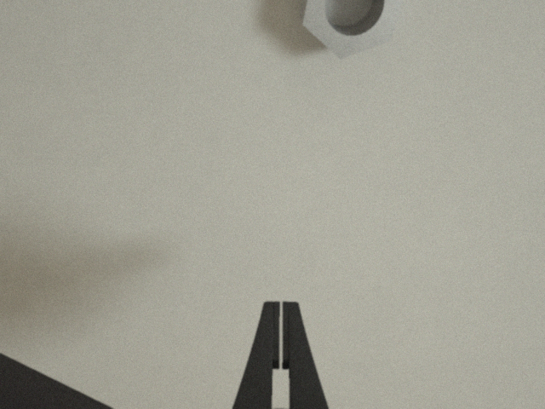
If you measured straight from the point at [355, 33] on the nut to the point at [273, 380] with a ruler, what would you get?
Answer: 22.7 centimeters
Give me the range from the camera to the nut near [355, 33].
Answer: 15.3 centimeters
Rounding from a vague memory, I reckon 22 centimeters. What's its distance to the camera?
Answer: 15.3 centimeters
